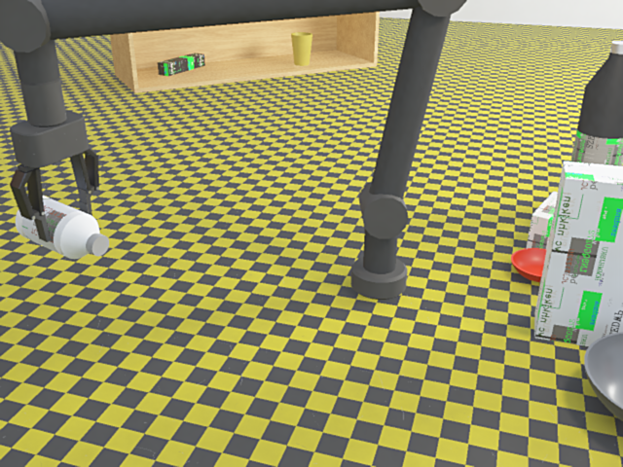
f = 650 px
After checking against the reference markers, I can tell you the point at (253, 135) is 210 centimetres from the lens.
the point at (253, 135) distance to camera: 210 centimetres.
